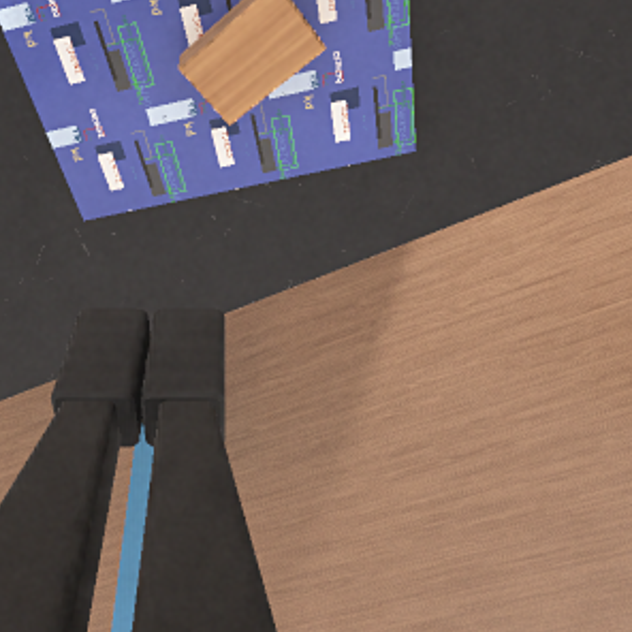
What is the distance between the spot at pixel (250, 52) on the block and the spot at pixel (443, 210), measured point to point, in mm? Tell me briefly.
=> approx 216 millimeters
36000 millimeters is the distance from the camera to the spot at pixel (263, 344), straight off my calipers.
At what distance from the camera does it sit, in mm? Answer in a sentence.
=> Roughly 1860 millimeters. The 36000 millimeters figure must have the wrong number or unit.
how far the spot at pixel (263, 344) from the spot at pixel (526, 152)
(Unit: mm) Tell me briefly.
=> Around 1477 millimeters, point to point.
